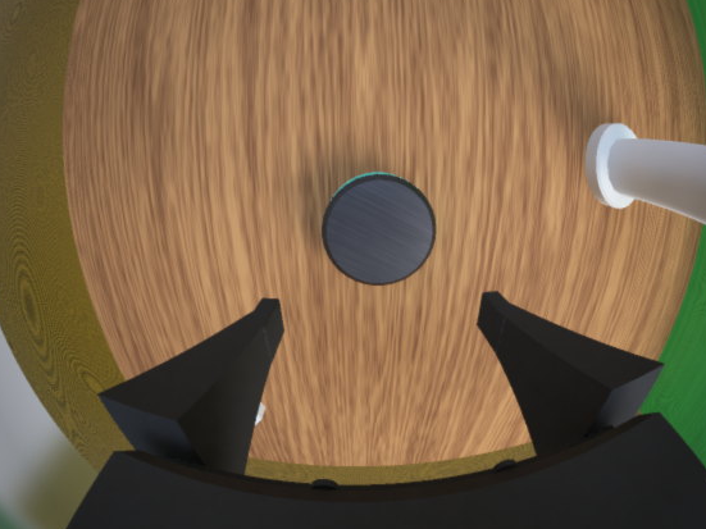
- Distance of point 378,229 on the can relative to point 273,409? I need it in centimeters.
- Around 26.6 cm.
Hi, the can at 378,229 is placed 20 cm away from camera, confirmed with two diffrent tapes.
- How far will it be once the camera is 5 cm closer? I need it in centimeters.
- It works out to 15 cm.
